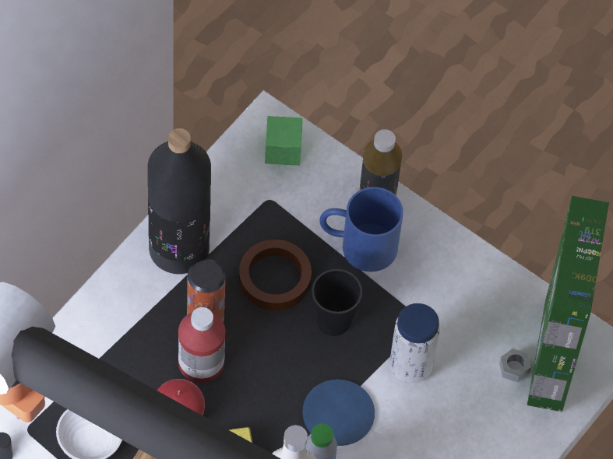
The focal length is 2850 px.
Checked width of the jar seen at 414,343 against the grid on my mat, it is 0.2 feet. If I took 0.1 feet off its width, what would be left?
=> 0.1 feet
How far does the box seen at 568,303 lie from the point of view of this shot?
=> 12.3 feet
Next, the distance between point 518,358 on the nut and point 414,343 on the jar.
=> 0.6 feet
